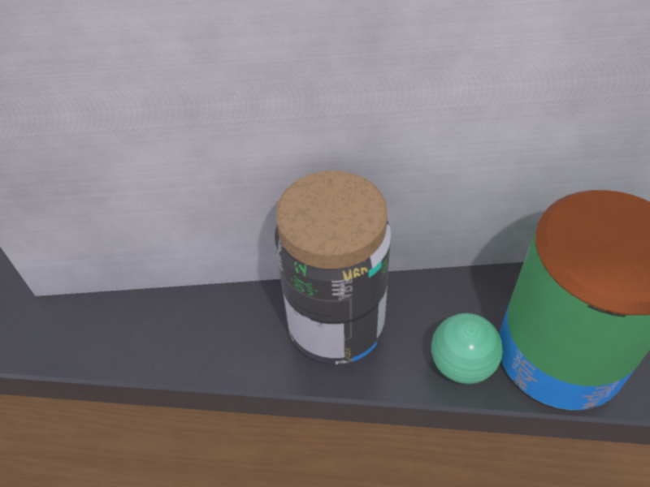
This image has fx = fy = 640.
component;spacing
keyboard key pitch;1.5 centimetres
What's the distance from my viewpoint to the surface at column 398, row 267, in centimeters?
42.4

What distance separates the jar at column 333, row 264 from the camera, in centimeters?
30.5

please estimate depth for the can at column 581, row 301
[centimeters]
28.5

